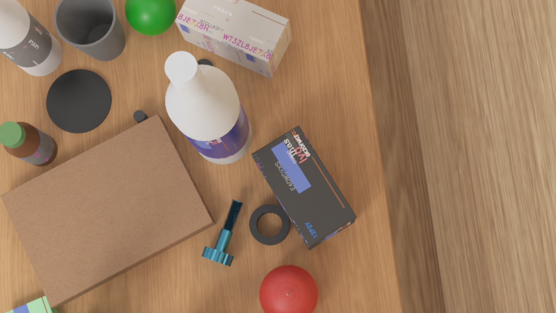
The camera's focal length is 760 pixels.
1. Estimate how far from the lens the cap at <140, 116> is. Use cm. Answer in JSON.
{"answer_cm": 97}
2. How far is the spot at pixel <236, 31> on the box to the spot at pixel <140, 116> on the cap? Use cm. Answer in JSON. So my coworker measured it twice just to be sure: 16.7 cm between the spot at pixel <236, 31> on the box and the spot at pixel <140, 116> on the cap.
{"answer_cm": 16.7}
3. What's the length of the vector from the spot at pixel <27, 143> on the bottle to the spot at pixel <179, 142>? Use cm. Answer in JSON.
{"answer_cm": 18.9}
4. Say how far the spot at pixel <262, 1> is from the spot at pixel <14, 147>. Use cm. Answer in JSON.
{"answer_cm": 37.2}
